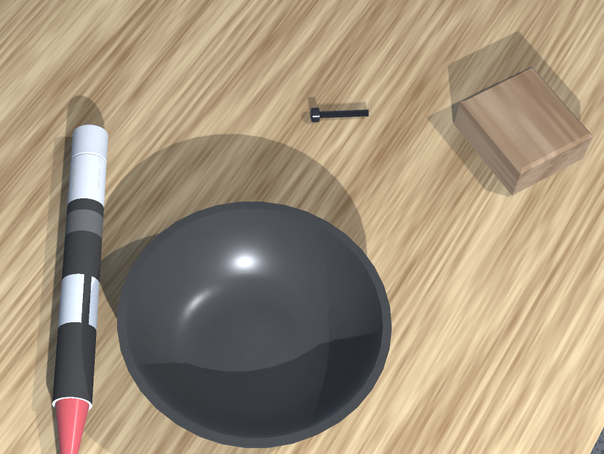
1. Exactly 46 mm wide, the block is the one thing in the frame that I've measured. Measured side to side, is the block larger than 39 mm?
Yes
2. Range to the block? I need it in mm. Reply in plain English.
That's 607 mm.
